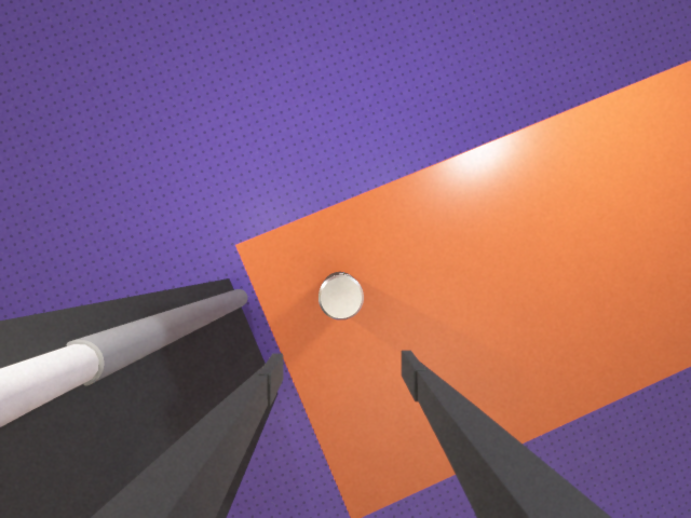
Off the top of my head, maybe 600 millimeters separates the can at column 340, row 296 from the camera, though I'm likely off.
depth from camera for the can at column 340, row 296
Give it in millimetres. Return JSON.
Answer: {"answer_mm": 416}
